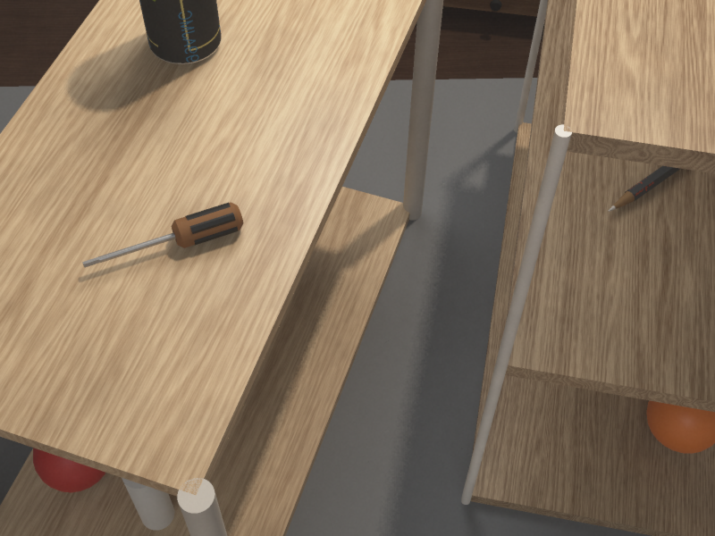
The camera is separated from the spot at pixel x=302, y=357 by 905 mm.
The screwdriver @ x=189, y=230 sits 604 mm from the camera.
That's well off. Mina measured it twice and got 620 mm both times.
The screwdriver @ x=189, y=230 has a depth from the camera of 620 mm.
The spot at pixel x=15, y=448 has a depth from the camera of 886 mm.
